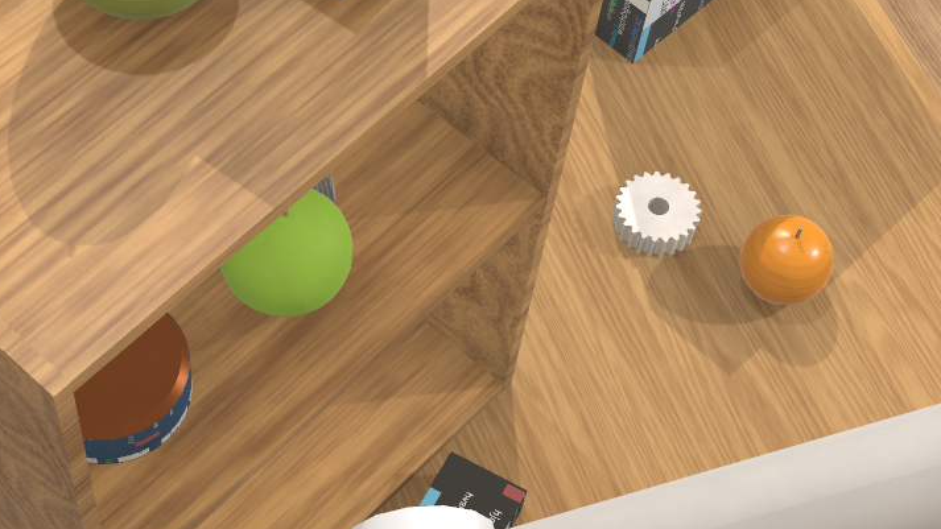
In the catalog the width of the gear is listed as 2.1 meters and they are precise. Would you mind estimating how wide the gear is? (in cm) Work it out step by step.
2.1 meters can't be right, so I'll go by the picture.
Distance ≈ 121.3 cm
Opposite edges: (615, 202), (697, 225)
Size in the image = √((697 − 615)² + (225 − 202)²) = 85 px
Focal length ≈ 1790 px
Physical size = distance × size in the image ÷ focal length = 121.3 × 85 ÷ 1790 = 5.8 cm
